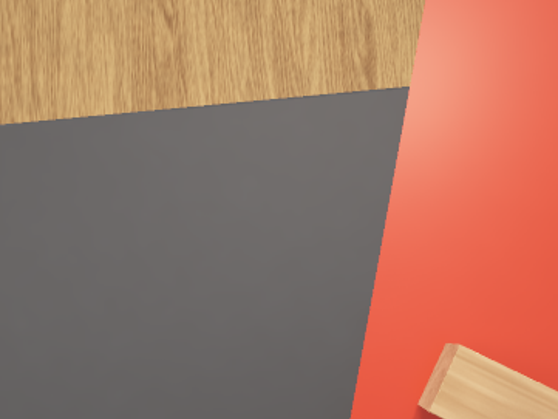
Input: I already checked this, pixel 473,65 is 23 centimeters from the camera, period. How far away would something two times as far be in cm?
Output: 46 centimeters.
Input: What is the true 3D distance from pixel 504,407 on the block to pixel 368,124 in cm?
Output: 11.7 centimeters.
